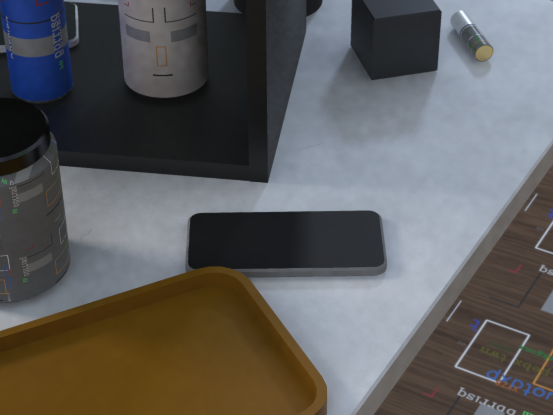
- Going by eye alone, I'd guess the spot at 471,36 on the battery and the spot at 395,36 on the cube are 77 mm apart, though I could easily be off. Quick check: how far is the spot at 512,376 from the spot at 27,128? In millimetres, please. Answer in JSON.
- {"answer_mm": 1424}
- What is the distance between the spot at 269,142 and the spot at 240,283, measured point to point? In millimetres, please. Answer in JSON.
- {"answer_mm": 157}
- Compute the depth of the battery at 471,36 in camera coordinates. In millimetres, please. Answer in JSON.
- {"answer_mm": 1295}
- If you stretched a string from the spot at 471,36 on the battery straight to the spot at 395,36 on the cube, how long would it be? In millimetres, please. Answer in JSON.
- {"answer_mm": 91}
